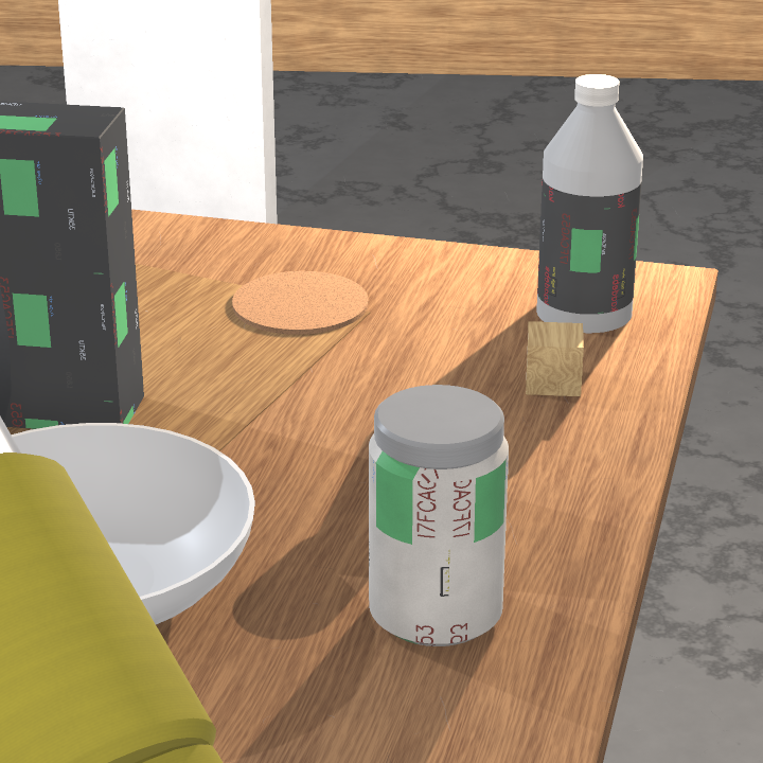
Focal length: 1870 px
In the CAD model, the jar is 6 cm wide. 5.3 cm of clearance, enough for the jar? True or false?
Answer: false
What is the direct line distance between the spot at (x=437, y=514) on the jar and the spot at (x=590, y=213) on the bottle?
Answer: 33.6 cm
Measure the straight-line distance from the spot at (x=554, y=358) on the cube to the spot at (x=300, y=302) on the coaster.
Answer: 18.5 cm
